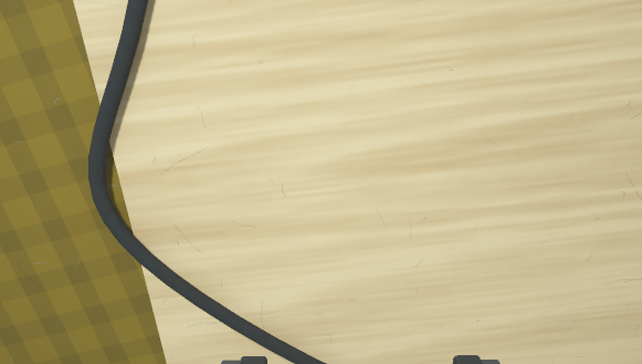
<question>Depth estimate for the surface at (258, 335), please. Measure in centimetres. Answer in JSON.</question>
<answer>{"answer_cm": 24.7}</answer>
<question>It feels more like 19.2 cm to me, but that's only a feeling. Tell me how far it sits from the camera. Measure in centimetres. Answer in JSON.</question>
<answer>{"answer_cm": 24.7}</answer>
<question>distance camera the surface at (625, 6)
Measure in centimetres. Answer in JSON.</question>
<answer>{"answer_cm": 21.3}</answer>
